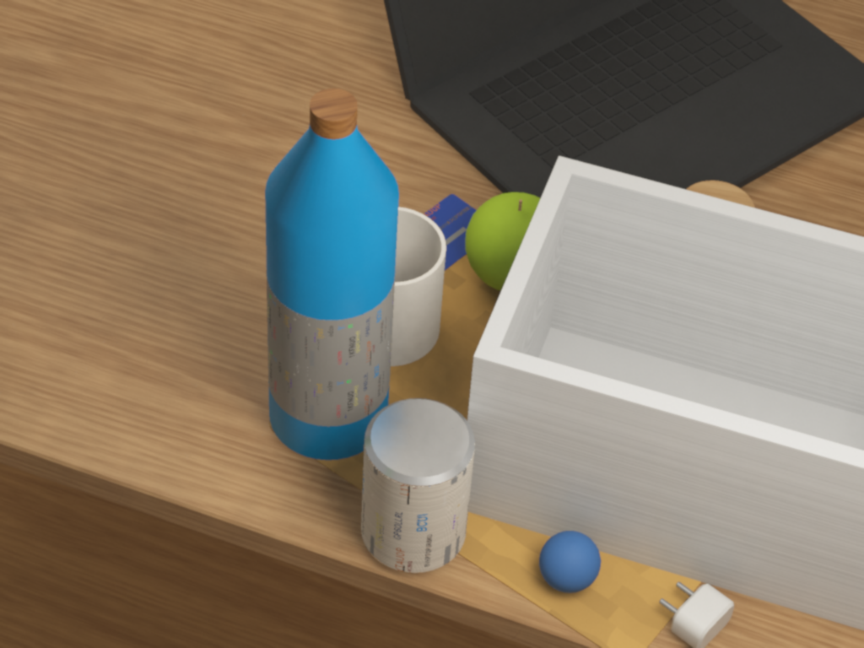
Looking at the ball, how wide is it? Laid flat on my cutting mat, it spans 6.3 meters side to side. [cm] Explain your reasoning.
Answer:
6.3 meters can't be right, so I'll go by the picture.
Distance from the camera ≈ 142.6 cm
Opposite edges: (539, 561), (600, 561)
Size in the image = 600 − 539 = 61 px
Focal length ≈ 2080 px
Physical size = distance from the camera × size in the image / focal length = 142.6 × 61 / 2080 = 4.2 cm
